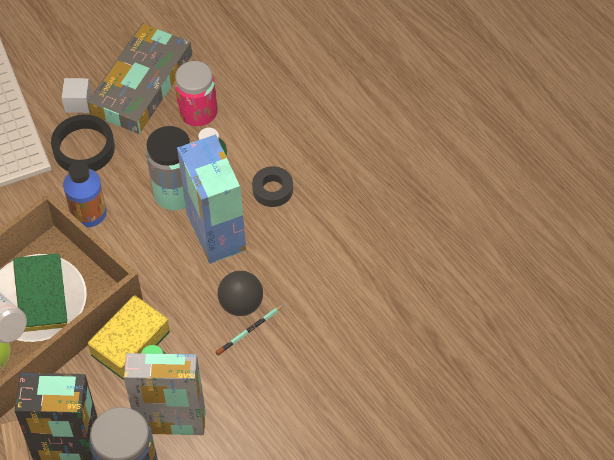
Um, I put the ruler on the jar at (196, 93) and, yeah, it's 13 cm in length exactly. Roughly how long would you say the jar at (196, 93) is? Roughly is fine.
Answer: 13 cm
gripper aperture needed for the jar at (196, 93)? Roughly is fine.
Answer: around 7 cm
